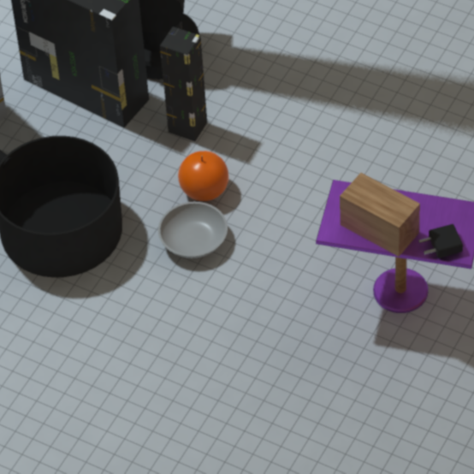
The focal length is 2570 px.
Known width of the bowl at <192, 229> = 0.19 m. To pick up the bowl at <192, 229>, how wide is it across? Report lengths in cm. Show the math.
Real span ≈ 19.0 cm (from the question)
No estimate is needed, so the answer is 19.0 cm.
